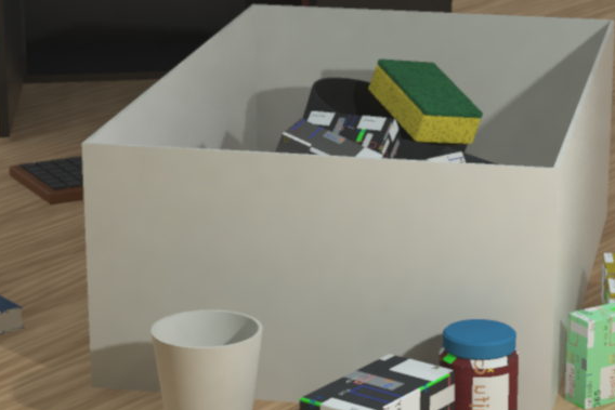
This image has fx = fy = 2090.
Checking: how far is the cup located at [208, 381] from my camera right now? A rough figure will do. Roughly 1.6 m.
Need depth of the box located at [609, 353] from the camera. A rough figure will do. Roughly 1.8 m.
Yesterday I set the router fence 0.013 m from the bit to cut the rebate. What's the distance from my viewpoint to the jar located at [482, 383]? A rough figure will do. Roughly 1.7 m.
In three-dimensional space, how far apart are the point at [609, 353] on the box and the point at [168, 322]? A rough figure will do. Roughly 0.4 m.
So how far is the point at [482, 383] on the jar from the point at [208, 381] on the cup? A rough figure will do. Roughly 0.2 m.
